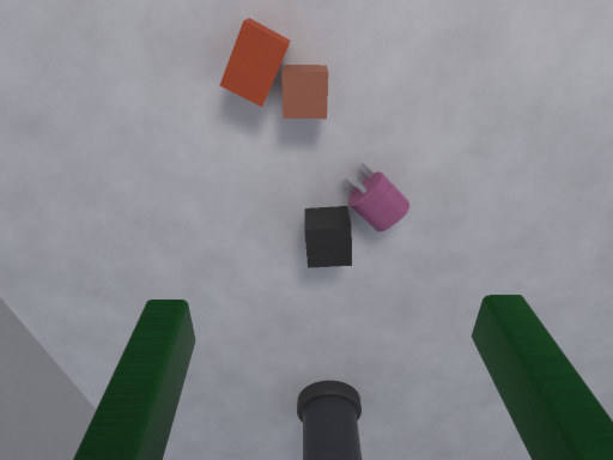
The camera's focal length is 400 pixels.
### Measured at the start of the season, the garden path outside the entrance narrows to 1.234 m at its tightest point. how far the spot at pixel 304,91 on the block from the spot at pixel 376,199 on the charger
0.117 m

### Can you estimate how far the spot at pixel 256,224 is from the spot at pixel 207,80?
0.148 m

